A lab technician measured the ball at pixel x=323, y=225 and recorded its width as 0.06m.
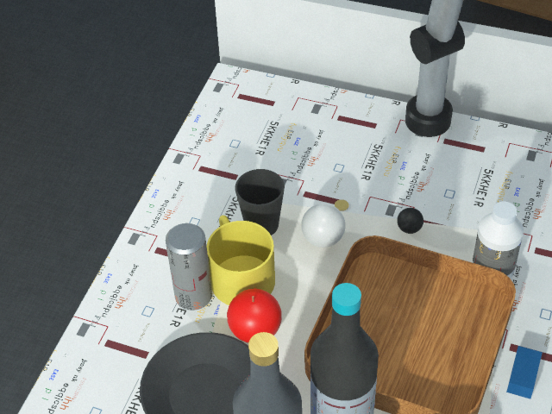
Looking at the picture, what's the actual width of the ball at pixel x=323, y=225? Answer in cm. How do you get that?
Physical size = 6.0 cm (as stated)
No estimate is needed, so the answer is 6.0 cm.
